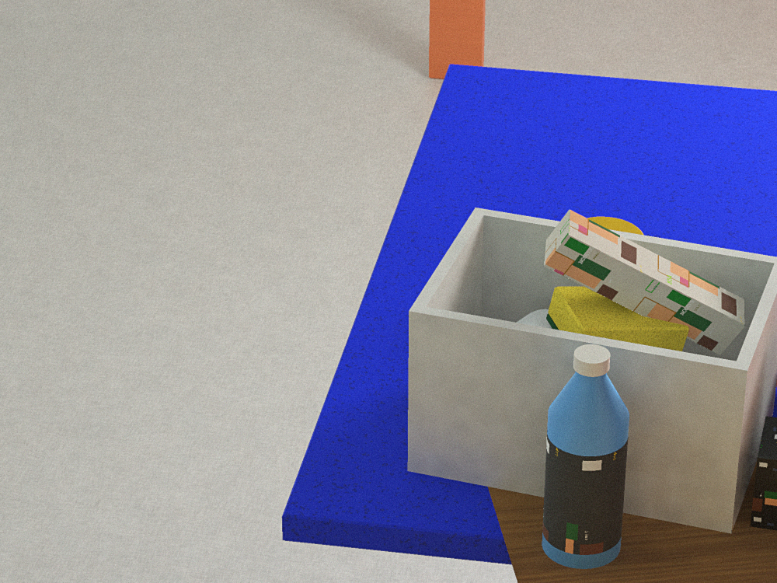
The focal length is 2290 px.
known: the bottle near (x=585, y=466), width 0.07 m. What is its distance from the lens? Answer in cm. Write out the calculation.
Actual size ≈ 7.0 cm (given)
Edge pixels: (546, 454), (626, 458)
Size in pixels = √((626 − 546)² + (458 − 454)²) = 80 px
Distance = focal length × actual size / size in pixels = 2290 × 7.0 / 80 = 200.4 cm
